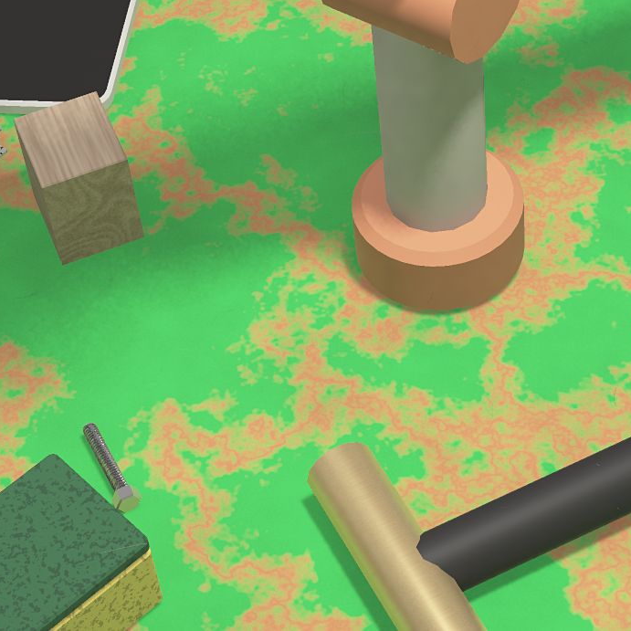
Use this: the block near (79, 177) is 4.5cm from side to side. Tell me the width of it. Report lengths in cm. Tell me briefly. Using the given value, 4.5cm.
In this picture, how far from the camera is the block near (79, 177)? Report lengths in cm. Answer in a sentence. That's 97.9cm.
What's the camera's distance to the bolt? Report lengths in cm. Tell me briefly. Depth: 91.6cm.
